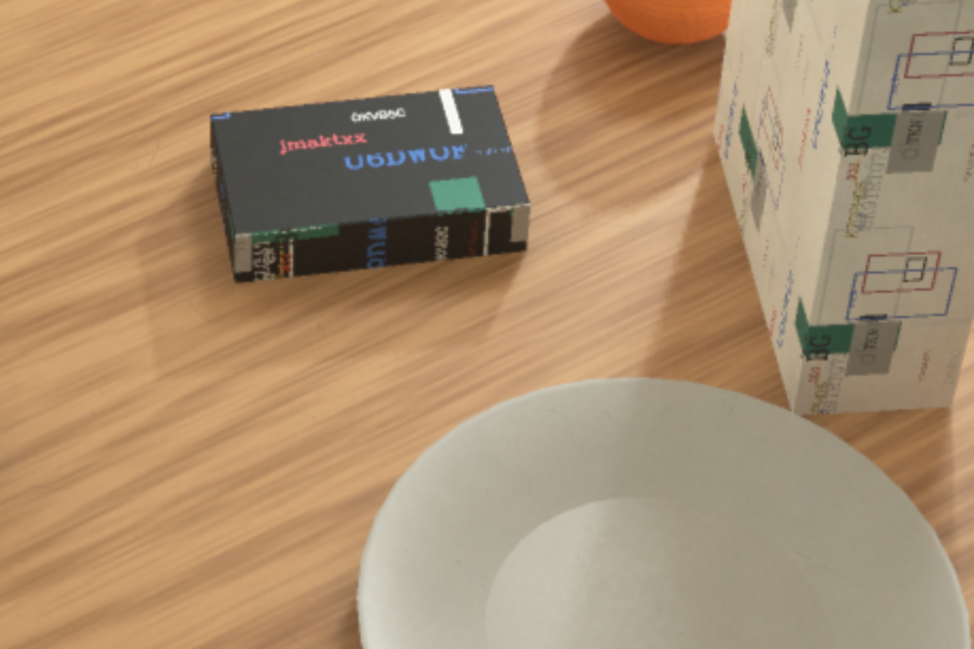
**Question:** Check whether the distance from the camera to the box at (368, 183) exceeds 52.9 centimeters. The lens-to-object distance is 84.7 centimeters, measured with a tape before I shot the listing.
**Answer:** Yep

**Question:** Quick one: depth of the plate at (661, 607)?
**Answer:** Around 74.8 centimeters

